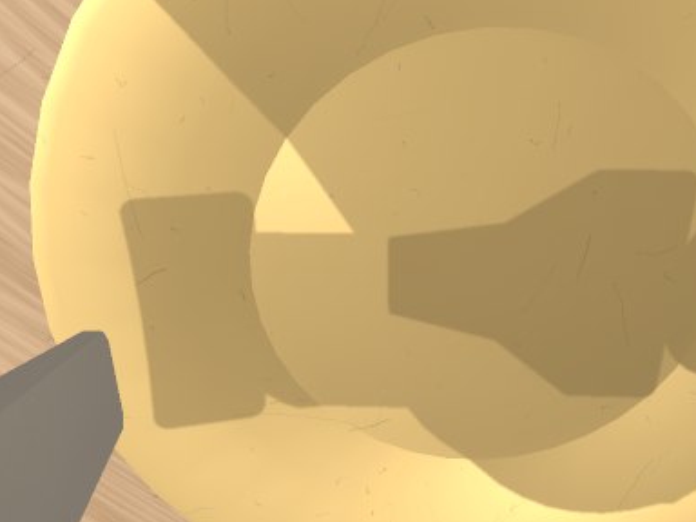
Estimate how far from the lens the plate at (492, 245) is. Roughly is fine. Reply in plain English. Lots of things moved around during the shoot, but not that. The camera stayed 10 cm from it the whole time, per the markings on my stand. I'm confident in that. No need to estimate: it's 10 cm.
